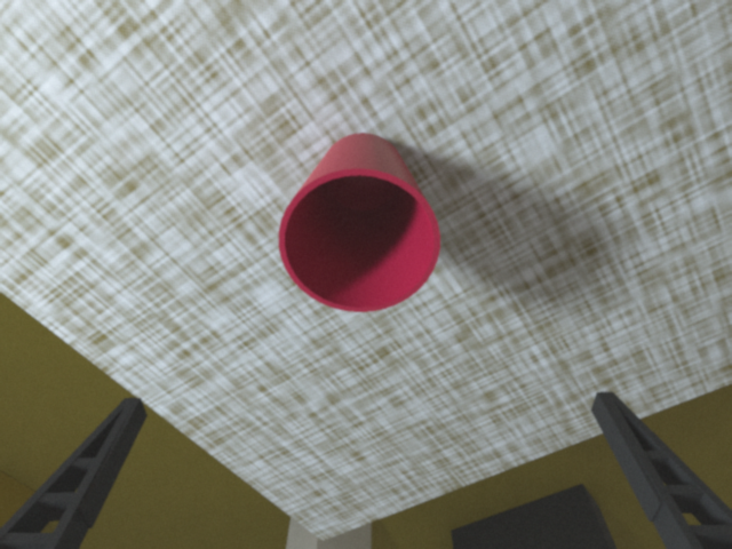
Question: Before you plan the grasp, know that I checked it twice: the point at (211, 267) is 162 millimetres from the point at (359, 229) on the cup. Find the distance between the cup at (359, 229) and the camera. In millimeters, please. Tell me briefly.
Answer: 405 mm from the camera.

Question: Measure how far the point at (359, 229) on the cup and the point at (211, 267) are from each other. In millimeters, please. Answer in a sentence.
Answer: It comes to 162 mm.

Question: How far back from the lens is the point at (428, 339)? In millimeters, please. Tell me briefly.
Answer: 512 mm.

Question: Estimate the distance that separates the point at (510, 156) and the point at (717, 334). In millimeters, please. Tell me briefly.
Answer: 312 mm

